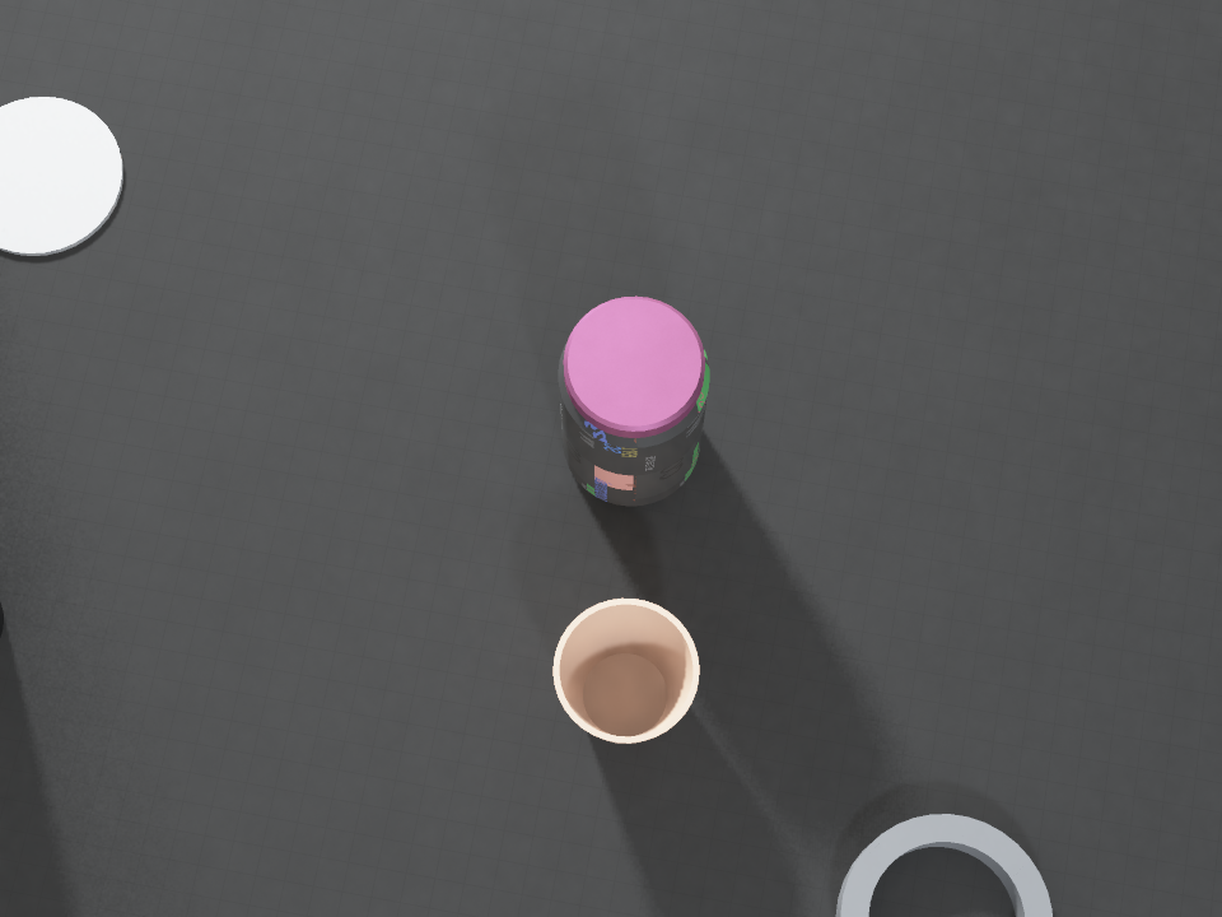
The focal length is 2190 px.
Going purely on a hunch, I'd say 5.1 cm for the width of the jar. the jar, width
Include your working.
Depth ≈ 103.7 cm
Edges: (561, 405), (707, 397)
Apparent size = √((707 − 561)² + (405 − 397)²) = 146 px
True size = depth × apparent size ÷ focal length = 103.7 × 146 ÷ 2190 = 6.9 cm
